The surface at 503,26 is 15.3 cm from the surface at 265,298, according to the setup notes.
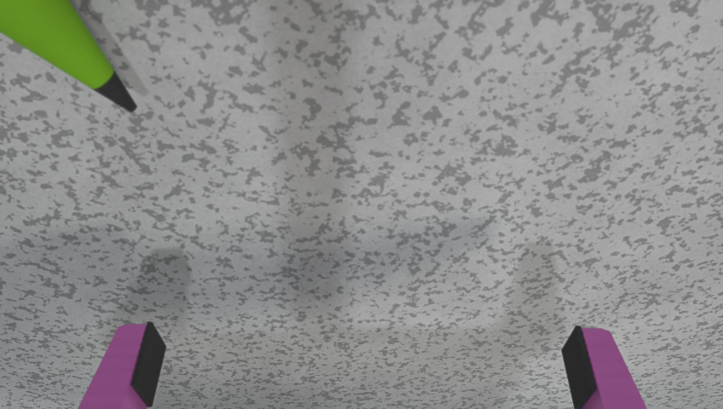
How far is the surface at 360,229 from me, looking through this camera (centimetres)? 21.6
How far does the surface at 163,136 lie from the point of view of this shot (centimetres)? 17.7
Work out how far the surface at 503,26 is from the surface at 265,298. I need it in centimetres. 15.3
